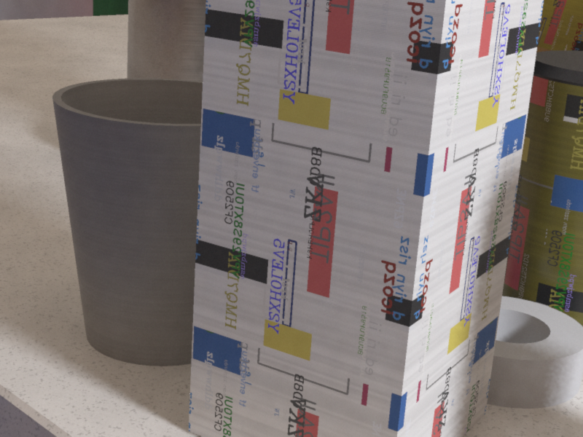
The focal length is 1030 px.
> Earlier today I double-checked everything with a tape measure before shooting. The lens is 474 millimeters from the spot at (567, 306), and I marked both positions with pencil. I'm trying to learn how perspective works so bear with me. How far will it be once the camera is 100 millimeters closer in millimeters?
374 millimeters
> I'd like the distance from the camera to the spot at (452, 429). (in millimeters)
374 millimeters
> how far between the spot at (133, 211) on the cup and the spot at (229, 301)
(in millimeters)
67 millimeters
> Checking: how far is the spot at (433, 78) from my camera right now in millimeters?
293 millimeters
